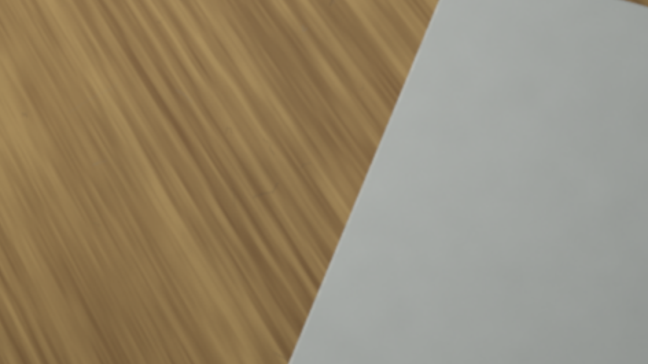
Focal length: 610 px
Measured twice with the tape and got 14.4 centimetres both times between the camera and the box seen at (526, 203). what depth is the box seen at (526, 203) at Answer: 14.4 centimetres
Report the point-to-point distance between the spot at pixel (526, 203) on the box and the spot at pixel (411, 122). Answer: 3.3 centimetres
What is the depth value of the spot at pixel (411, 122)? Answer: 15.3 centimetres
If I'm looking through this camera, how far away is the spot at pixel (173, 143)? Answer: 26 centimetres
